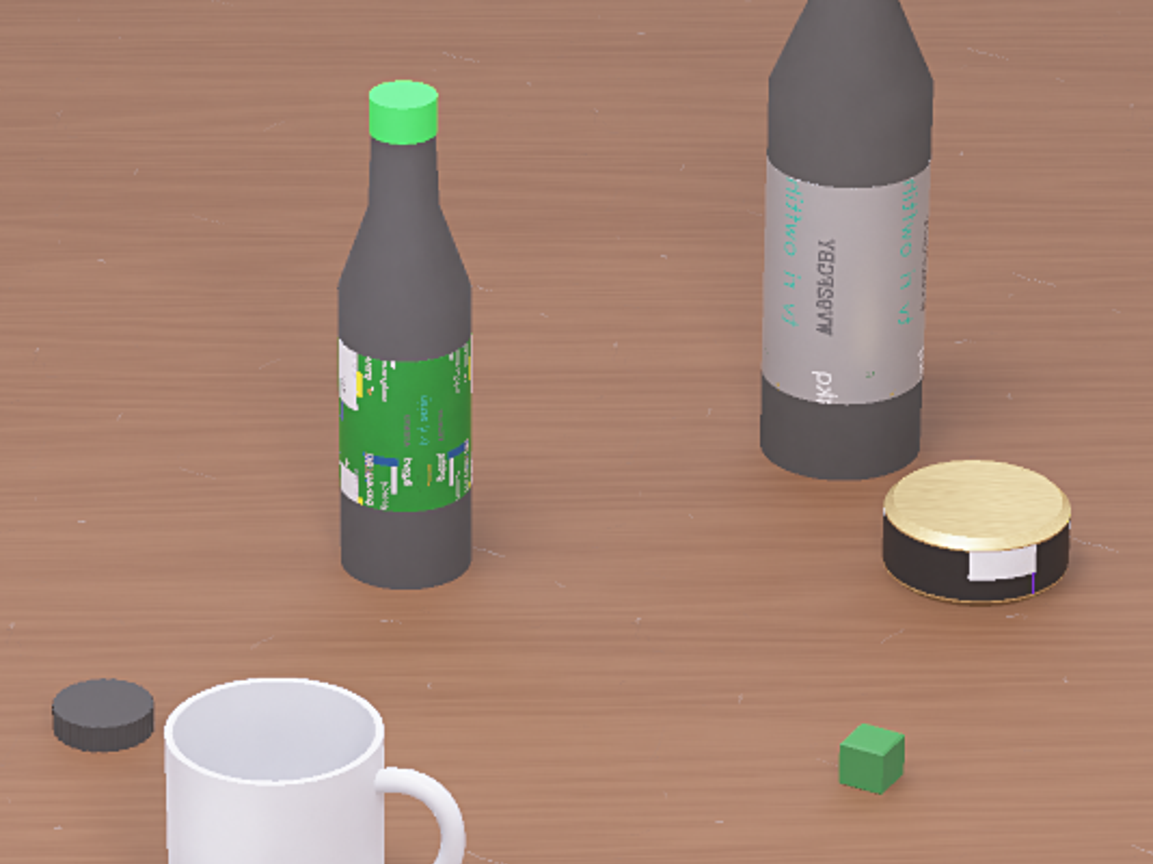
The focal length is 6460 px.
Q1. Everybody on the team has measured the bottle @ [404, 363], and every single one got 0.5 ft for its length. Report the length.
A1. 0.5 ft.

